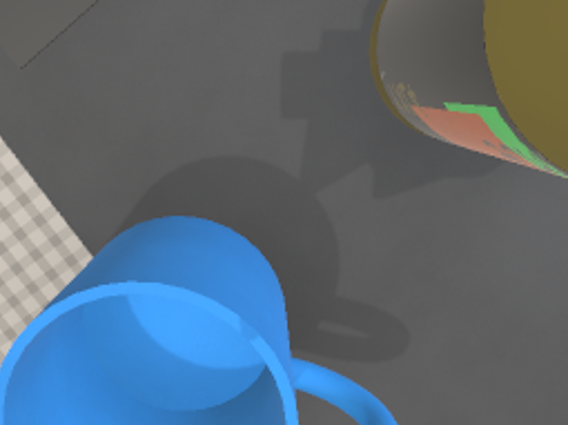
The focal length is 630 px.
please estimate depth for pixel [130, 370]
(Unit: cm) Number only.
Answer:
22.9
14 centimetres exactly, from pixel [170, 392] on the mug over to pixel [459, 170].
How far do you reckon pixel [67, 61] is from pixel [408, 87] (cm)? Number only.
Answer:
12.3
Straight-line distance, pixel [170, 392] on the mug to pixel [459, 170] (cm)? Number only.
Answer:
14
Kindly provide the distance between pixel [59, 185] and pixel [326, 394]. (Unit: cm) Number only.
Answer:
12.5
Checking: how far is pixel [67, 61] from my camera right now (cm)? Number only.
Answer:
22.3
